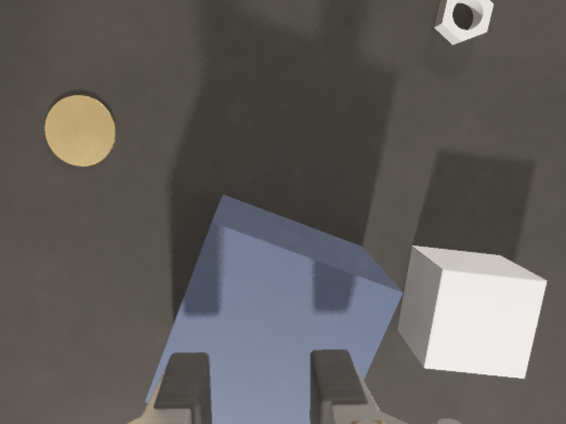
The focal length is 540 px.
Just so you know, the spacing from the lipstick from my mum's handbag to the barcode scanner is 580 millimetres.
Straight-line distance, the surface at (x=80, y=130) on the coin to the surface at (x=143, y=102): 25 millimetres.
